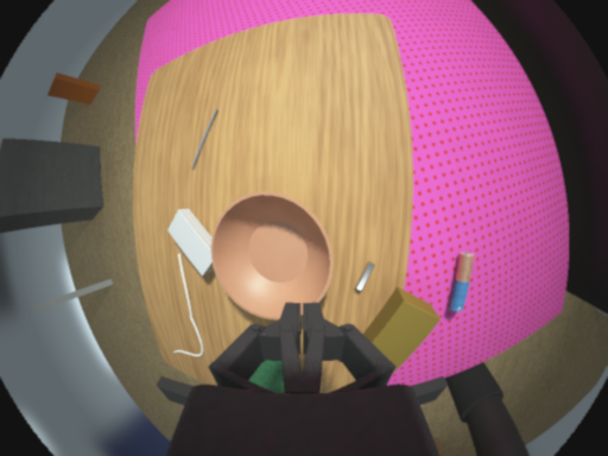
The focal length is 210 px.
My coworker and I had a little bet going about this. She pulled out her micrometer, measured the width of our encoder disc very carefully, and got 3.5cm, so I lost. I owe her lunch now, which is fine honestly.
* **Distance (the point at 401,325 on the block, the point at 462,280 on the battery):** 8.3cm
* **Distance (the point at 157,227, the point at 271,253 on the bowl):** 20.2cm
